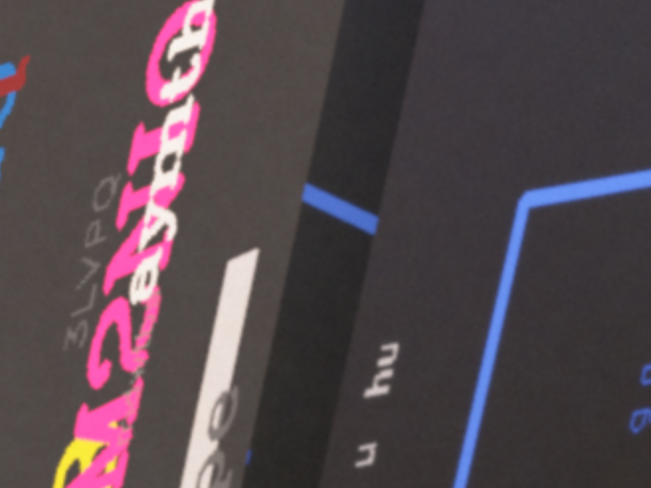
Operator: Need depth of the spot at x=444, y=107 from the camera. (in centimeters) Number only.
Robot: 57.1
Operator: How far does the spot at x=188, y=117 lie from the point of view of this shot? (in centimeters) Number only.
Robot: 50.1
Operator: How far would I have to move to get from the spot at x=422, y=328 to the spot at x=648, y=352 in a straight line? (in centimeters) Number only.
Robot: 4.4
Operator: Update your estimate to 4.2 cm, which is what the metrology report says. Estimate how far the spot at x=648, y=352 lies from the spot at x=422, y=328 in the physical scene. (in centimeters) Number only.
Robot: 4.2
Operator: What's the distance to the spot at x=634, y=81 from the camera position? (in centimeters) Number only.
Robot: 56.4
